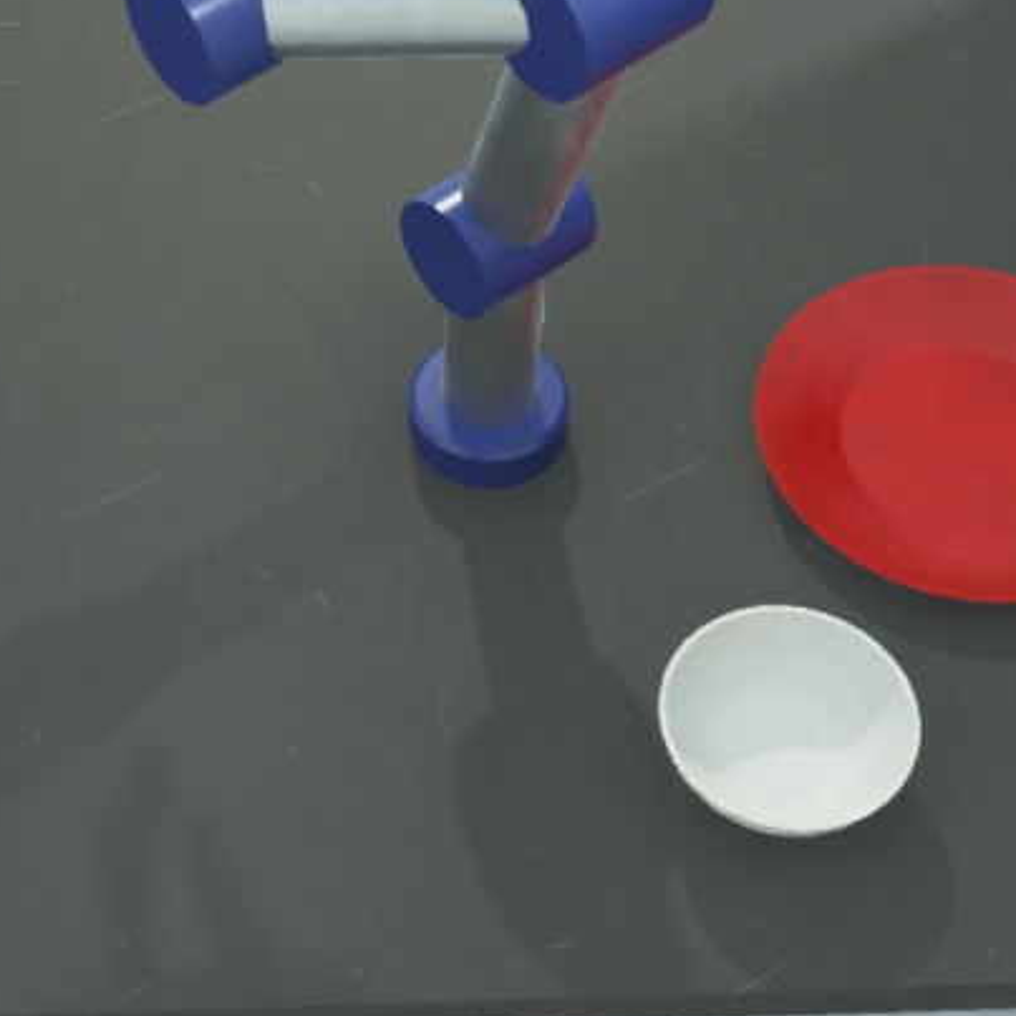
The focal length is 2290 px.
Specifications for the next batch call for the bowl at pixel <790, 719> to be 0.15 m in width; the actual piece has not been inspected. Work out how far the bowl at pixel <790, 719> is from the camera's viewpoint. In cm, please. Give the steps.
Real size ≈ 13.1 cm
Edges: (700, 632), (876, 808)
Apparent size = sqrt((876 - 700)^2 + (808 - 632)^2) = 249 px
Depth = focal length * real size / apparent size = 2290 * 13.1 / 249 = 120.5 cm
